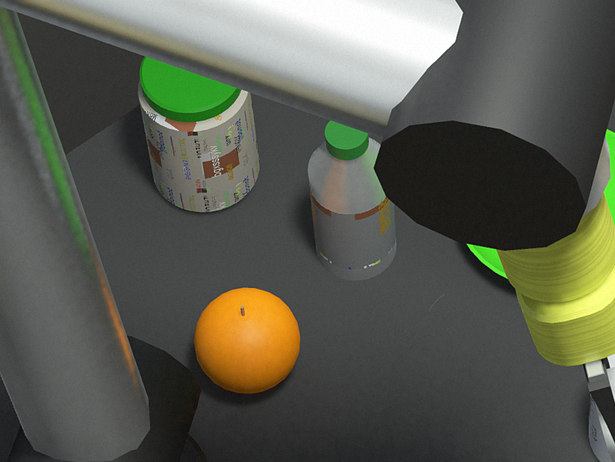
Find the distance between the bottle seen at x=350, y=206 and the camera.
2.05 meters
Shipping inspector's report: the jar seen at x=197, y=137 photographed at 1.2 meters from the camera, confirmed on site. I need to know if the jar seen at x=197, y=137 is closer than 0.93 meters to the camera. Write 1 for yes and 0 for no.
0
